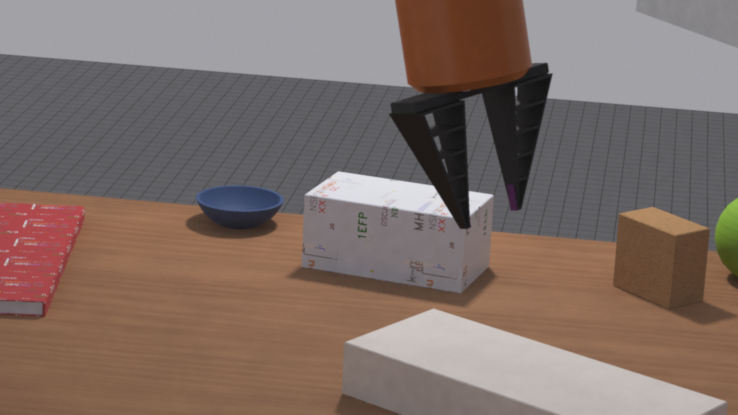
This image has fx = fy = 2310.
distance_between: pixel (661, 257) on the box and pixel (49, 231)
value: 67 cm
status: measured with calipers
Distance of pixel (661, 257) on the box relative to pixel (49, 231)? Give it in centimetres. 67 cm
